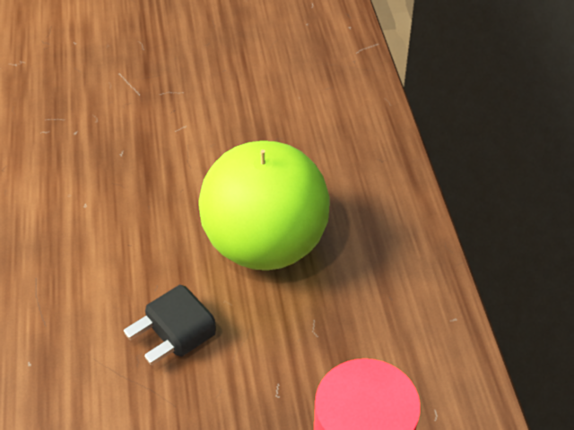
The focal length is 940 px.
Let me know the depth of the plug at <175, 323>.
0.542 m
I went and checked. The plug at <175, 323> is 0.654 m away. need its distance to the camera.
0.654 m
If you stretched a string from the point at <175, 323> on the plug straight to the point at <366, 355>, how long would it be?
0.136 m
